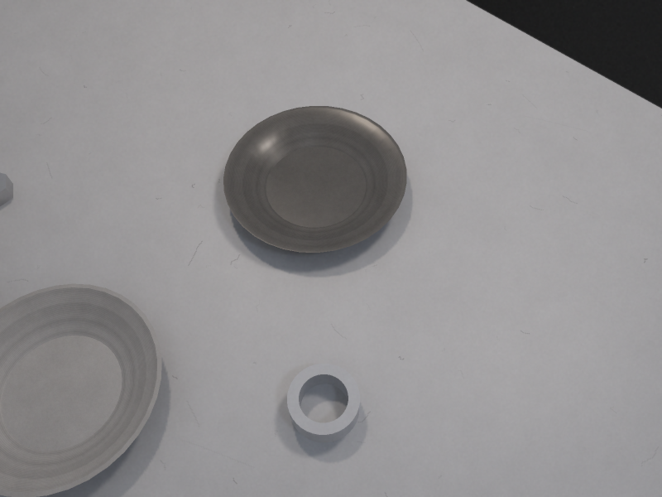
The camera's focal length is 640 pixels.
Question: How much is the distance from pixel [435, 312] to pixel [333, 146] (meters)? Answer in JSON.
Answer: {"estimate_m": 0.169}

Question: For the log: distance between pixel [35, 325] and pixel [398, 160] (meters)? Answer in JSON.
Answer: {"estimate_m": 0.296}

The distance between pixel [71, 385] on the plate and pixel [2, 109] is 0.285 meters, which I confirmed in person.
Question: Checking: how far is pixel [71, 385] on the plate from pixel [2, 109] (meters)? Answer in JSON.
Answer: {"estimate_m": 0.285}

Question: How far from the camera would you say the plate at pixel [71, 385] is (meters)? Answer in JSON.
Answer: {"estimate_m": 0.437}

